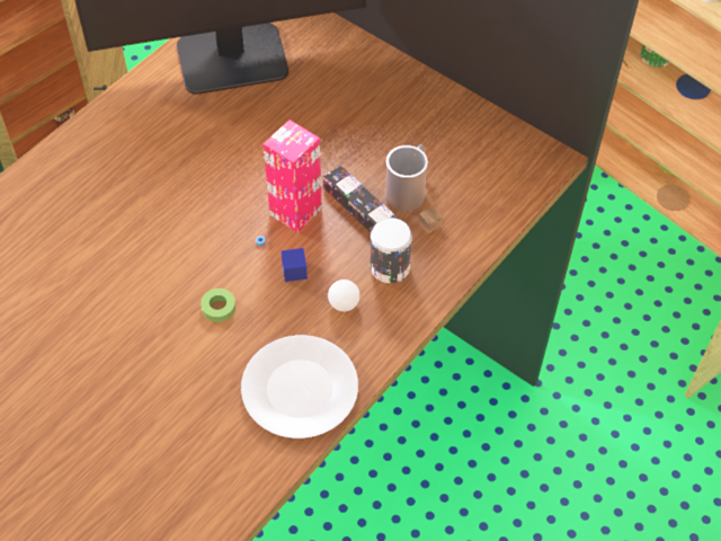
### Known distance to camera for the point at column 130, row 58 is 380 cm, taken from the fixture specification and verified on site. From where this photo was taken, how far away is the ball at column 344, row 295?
Roughly 211 cm.

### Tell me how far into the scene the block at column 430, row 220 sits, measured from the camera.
Roughly 223 cm.

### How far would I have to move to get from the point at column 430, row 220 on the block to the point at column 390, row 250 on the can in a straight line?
Roughly 17 cm.

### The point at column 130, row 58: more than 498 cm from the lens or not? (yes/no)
No.

